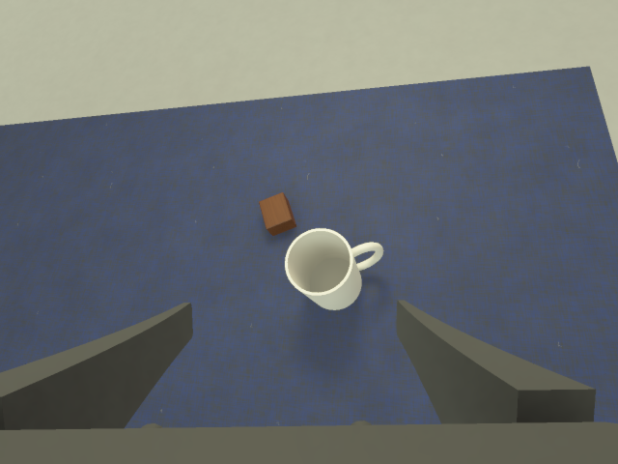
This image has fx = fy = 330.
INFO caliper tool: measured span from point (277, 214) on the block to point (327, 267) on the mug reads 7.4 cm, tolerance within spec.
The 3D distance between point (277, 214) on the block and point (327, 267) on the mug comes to 7.4 cm.
